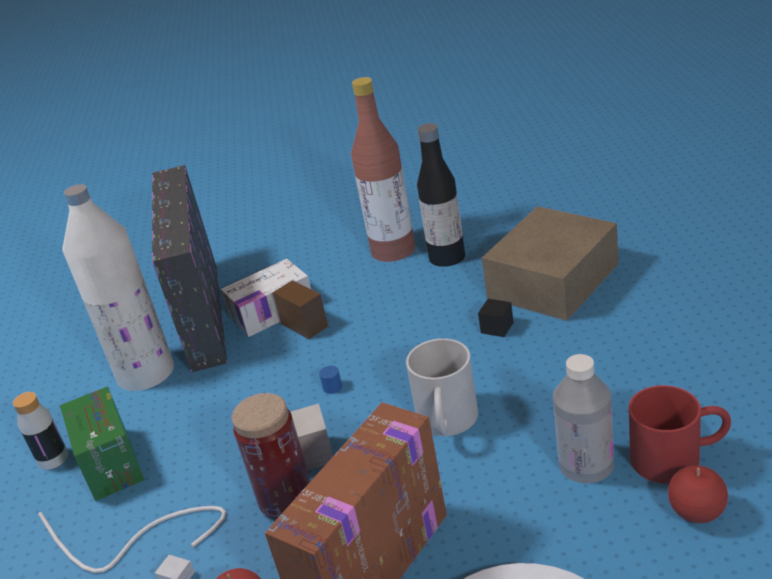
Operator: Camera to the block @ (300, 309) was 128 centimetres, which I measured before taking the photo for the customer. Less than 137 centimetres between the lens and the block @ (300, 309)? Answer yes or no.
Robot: Yes
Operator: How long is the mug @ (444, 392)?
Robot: 11.2 centimetres
